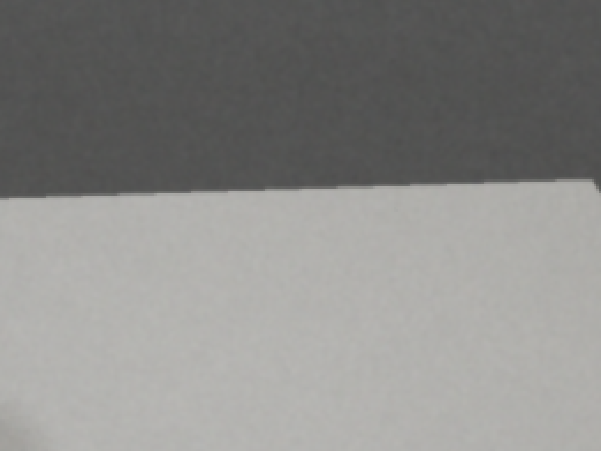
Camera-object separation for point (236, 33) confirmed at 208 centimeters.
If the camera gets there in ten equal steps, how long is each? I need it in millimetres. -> 208 mm
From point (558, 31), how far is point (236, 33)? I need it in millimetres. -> 673 mm
